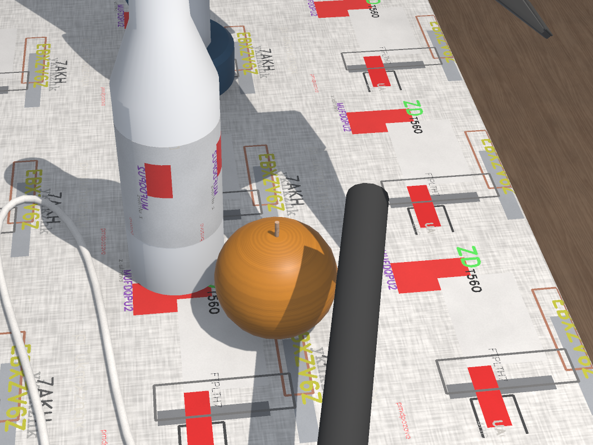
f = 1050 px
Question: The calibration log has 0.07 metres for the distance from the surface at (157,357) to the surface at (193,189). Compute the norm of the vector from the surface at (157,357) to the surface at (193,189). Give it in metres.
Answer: 0.07

